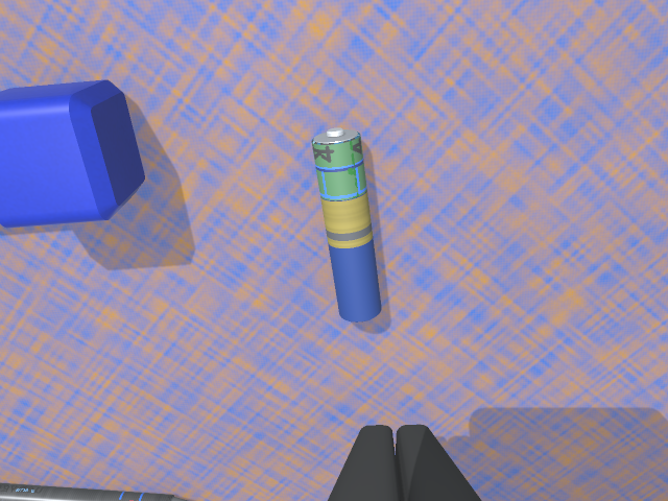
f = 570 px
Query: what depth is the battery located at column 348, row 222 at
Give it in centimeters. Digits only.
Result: 12.3
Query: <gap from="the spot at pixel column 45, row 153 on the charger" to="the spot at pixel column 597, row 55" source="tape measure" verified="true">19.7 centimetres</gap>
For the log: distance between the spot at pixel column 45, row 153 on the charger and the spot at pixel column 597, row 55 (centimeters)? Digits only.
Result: 19.7
